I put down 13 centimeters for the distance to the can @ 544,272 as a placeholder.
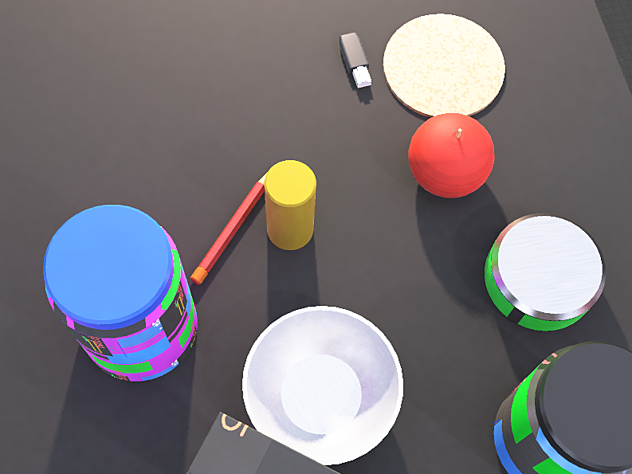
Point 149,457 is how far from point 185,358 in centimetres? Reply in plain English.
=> approx 7.5 centimeters
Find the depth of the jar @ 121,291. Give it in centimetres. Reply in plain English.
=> Roughly 55 centimeters.
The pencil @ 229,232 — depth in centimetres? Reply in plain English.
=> Around 70.7 centimeters.
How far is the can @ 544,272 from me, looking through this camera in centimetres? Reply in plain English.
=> Approximately 67.4 centimeters.
